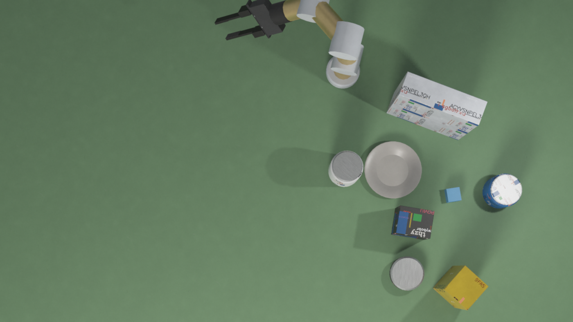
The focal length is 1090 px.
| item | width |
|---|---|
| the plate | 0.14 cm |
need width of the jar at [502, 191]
0.1 m, roughly.
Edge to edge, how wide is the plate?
0.14 cm can't be right. It looks like about 0.14 m.
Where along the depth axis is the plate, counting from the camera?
2.77 m, roughly.
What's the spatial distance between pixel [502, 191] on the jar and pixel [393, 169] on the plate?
About 0.28 m, straight-line.
